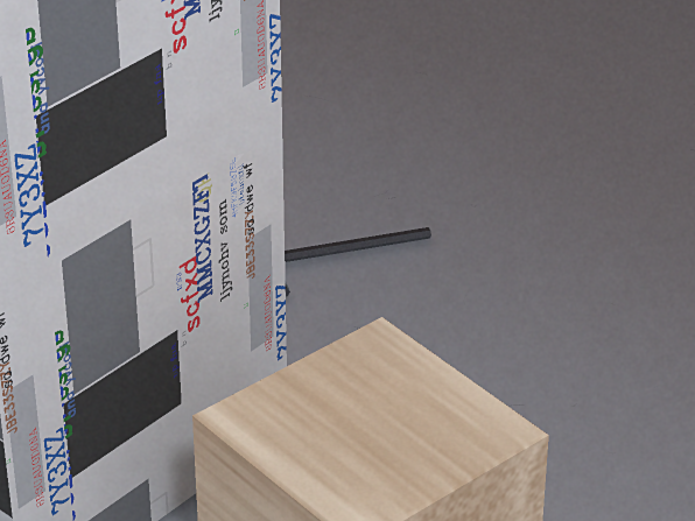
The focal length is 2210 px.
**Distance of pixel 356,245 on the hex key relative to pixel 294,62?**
109 millimeters

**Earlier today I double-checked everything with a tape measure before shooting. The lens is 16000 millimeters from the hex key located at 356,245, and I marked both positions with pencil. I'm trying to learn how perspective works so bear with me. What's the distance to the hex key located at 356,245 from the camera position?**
I think there's been a mix-up: it looks like 643 millimeters, not 16000 millimeters.

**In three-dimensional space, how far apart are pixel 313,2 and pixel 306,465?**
310 millimeters

